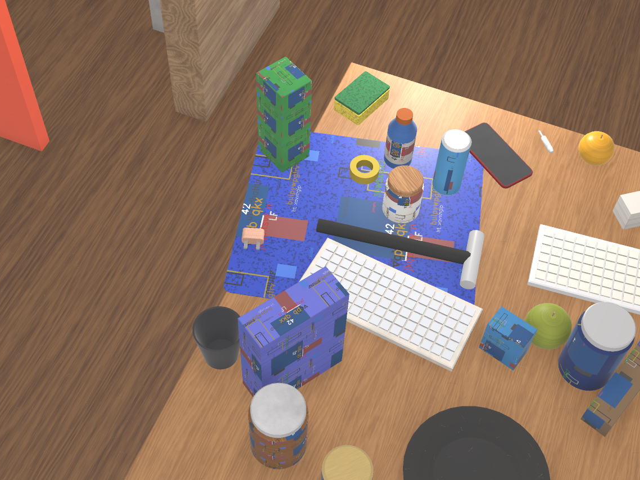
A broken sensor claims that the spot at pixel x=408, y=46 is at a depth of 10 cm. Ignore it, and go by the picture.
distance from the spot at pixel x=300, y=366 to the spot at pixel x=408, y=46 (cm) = 195
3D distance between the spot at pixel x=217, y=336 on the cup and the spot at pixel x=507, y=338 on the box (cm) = 47
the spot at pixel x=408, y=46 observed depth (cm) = 319
